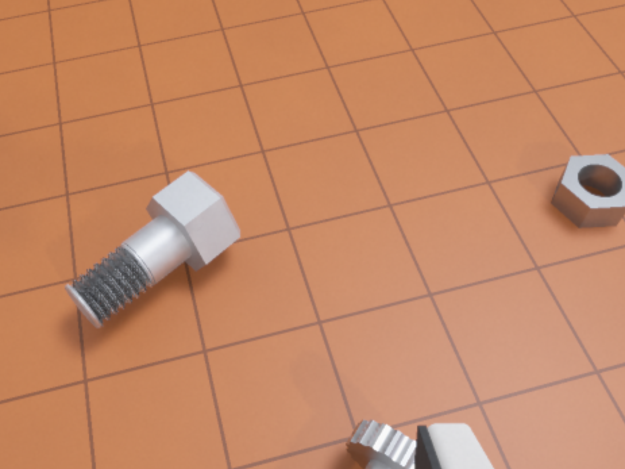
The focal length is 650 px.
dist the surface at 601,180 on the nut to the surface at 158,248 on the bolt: 0.178 m
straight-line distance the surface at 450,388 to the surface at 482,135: 0.119 m
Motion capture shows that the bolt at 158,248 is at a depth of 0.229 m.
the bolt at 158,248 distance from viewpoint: 0.229 m
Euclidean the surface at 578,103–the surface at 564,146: 0.028 m
